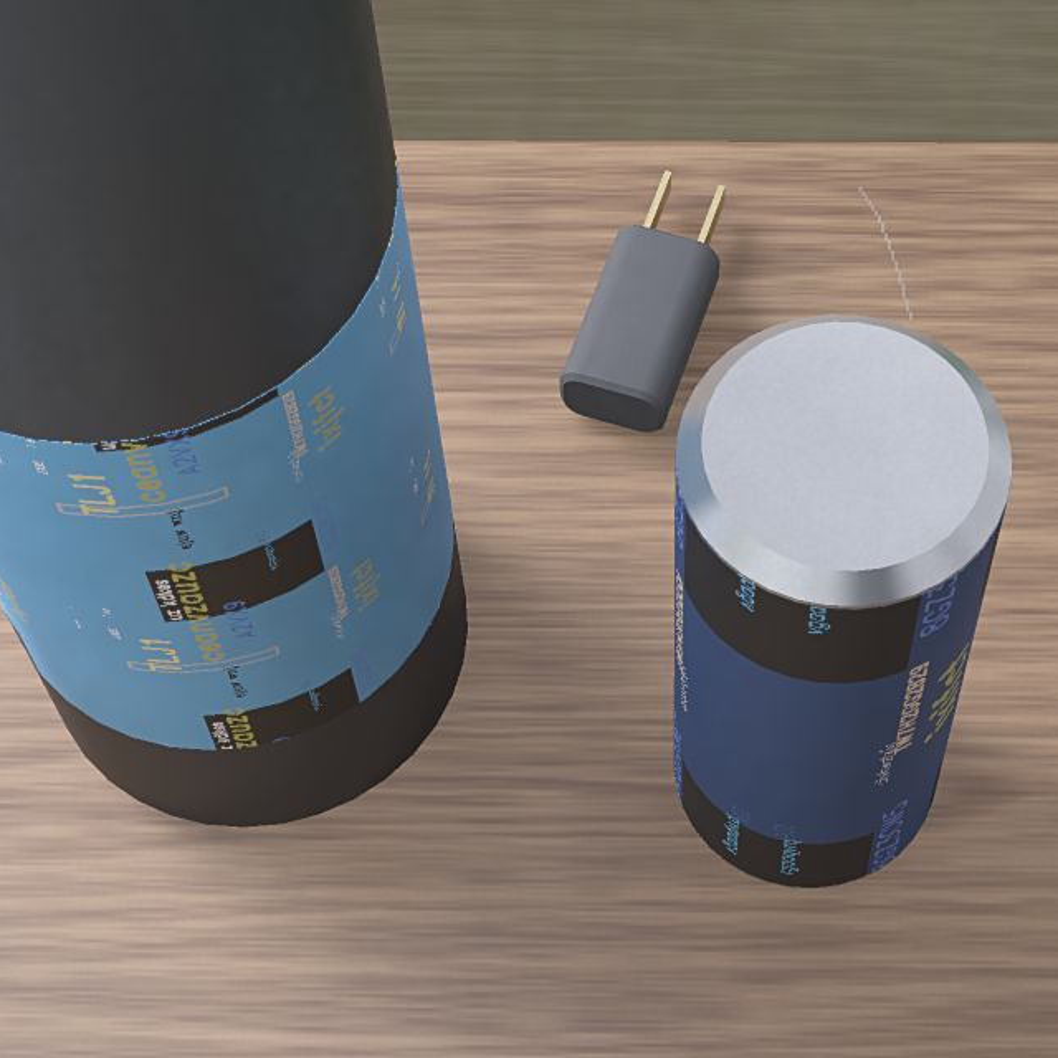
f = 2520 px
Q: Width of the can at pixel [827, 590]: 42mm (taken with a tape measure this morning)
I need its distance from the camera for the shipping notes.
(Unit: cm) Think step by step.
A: Real size = 4.2 cm (from the question)
Edge pixels: (674, 600), (980, 602)
Size in the image = √((980 − 674)² + (602 − 600)²) = 306 px
Depth = focal length × real size / size in the image = 2520 × 4.2 / 306 = 34.6 cm
